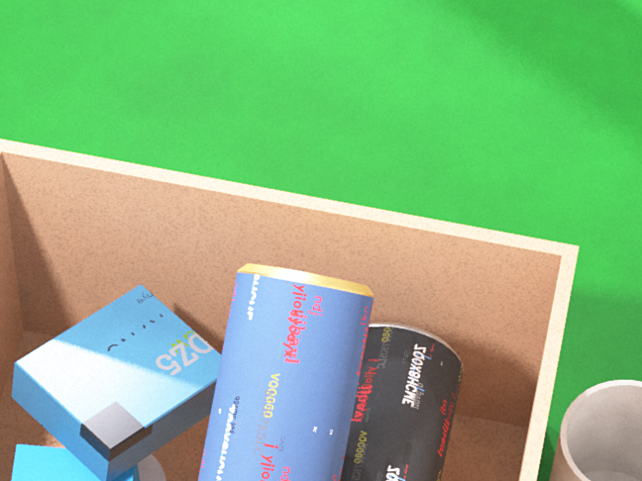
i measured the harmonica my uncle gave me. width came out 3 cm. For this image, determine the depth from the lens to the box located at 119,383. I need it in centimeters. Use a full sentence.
The camera is separated from the box located at 119,383 by 125.5 centimeters.
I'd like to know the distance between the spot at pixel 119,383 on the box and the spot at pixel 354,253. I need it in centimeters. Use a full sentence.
Measured in 3D, the distance from the spot at pixel 119,383 on the box to the spot at pixel 354,253 is 13.5 centimeters.
